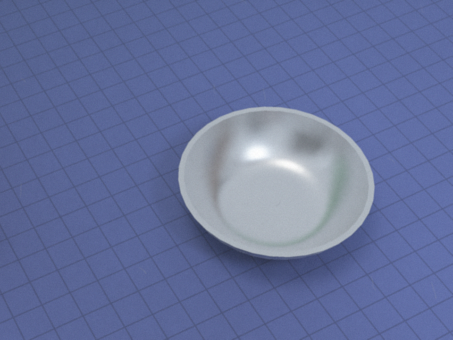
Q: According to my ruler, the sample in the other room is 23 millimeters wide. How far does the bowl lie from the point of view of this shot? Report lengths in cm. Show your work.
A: Actual span ~ 10.4 cm
Edges: (178, 178), (373, 188)
Span in the image = sqrt((373 - 178)**2 + (188 - 178)**2) = 195 px
Focal length ~ 910 px
Distance from the camera = focal length * actual span / span in the image = 910 * 10.4 / 195 = 48.5 cm
